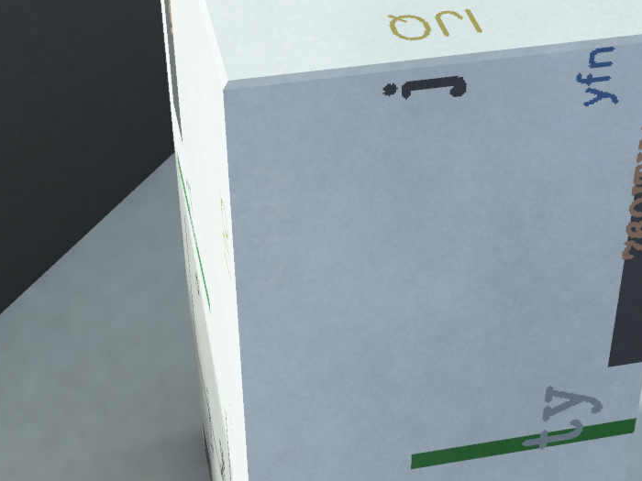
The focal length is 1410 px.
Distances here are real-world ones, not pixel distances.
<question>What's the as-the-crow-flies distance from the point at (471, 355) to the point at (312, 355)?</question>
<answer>2.5 centimeters.</answer>
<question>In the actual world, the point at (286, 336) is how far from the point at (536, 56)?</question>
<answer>5.4 centimeters.</answer>
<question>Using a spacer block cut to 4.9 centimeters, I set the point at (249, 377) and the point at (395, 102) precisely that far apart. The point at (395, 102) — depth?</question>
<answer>18.1 centimeters.</answer>
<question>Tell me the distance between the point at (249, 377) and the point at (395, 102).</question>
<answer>4.9 centimeters.</answer>
